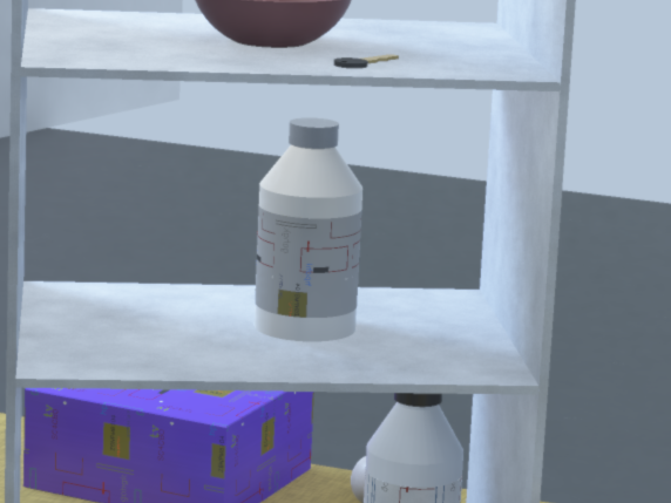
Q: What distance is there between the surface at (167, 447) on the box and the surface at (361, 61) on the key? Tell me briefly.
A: roughly 0.4 m
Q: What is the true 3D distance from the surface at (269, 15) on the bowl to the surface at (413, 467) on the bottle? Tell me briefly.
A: About 0.3 m apart.
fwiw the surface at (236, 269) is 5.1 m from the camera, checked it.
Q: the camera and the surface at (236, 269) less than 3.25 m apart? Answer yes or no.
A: no
